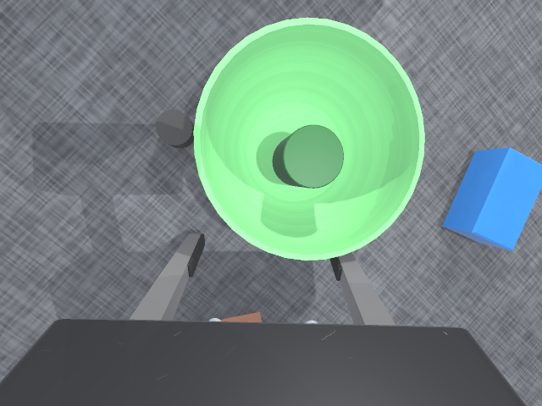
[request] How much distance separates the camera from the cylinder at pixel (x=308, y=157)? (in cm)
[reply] 13.9 centimeters.
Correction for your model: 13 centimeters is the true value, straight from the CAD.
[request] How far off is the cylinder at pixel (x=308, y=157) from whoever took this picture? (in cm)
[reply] 13 centimeters.
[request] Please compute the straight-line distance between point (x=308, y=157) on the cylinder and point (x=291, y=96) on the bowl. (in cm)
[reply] 5 centimeters.
